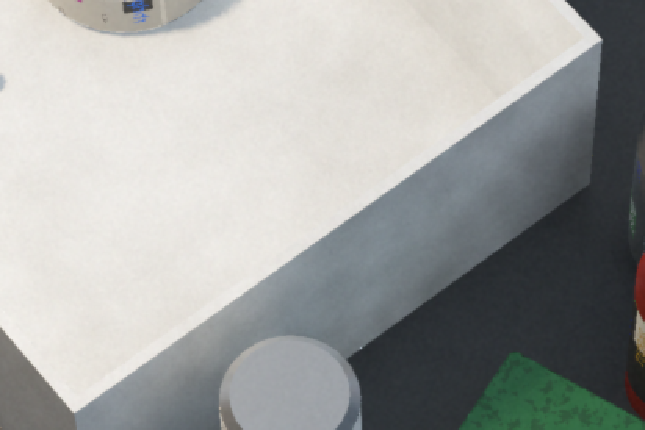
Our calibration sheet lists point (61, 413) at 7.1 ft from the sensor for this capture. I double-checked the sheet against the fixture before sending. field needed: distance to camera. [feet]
7.1 ft.
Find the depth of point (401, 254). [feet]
Approx. 7.5 ft.
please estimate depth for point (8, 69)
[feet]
Approx. 8 ft.
